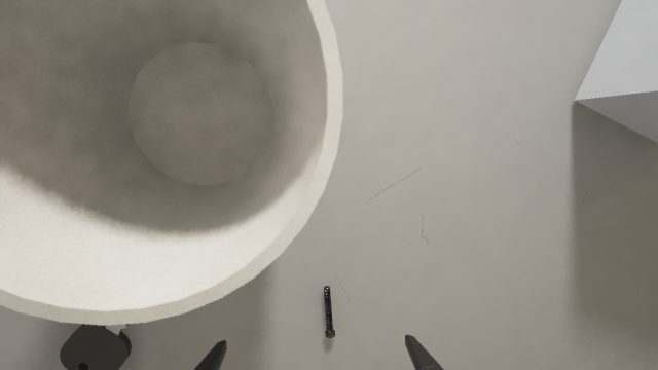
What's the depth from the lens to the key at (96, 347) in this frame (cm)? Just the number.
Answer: 14.6
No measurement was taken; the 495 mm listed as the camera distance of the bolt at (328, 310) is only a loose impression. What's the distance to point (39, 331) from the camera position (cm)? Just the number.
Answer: 14.6
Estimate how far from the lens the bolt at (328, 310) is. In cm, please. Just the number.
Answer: 15.6
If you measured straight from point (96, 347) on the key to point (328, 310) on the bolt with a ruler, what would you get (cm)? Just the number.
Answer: 9.8
